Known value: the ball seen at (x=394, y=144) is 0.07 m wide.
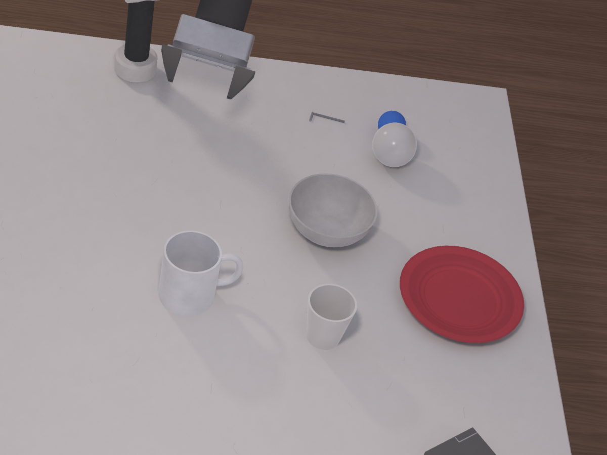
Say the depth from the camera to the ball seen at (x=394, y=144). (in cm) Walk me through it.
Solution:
Actual size ~ 7.0 cm (as stated)
Edges: (378, 160), (410, 129)
Size in the image = sqrt((410 - 378)**2 + (160 - 129)**2) = 45 px
Focal length ~ 1300 px
Distance = focal length * actual size / size in the image = 1300 * 7.0 / 45 = 202.2 cm
